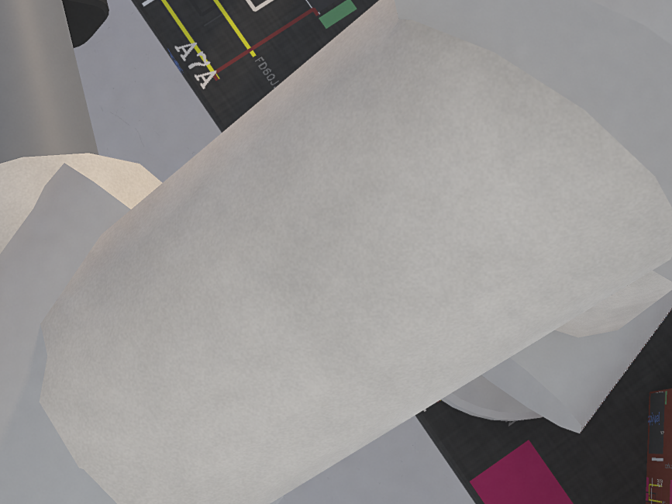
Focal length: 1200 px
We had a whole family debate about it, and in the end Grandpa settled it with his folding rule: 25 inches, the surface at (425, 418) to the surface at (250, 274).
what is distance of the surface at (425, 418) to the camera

37.3 inches.

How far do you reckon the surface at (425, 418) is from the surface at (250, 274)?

25 inches.

